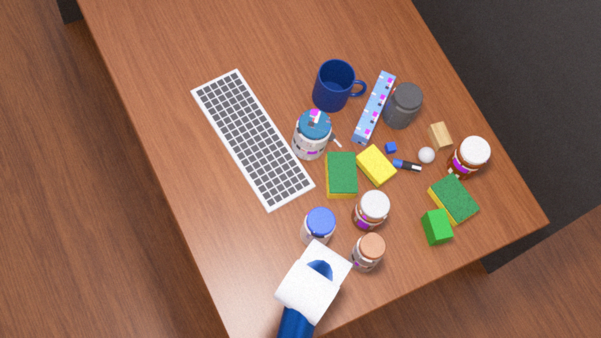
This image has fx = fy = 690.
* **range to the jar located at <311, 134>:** 1.54 meters
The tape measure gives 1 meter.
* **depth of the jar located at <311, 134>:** 1 meter
